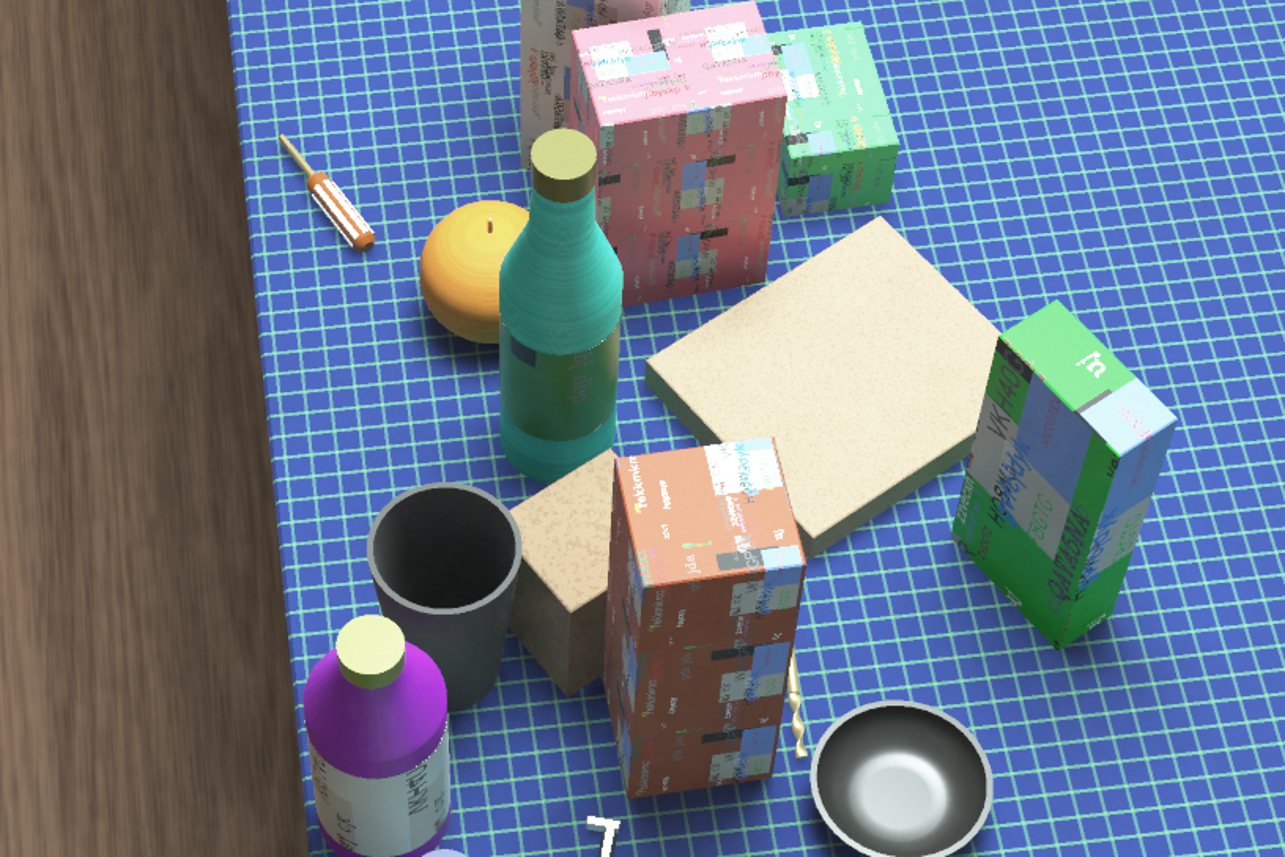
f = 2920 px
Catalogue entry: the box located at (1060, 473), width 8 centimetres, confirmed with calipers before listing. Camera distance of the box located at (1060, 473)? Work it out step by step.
Actual span = 8.0 cm (from the question)
Edges: (971, 446), (1148, 505)
Apparent span = √((1148 - 971)² + (505 - 446)²) = 187 px
Distance = focal length · actual span / apparent span = 2920 · 8.0 / 187 = 124.9 cm
